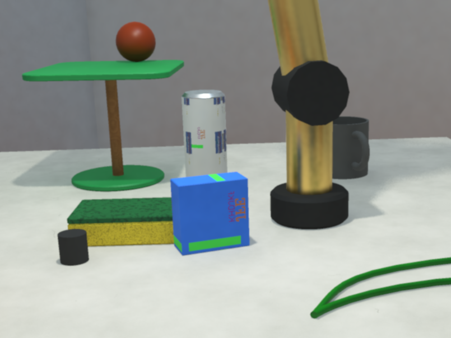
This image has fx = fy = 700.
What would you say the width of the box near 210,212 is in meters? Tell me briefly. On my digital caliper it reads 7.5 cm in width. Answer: 0.075 m
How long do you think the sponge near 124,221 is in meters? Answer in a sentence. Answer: It's 0.105 m long.
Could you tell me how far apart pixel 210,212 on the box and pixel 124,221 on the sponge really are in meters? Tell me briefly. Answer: Straight line: 0.093 m.
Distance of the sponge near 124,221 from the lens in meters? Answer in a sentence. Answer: That's 0.709 m.
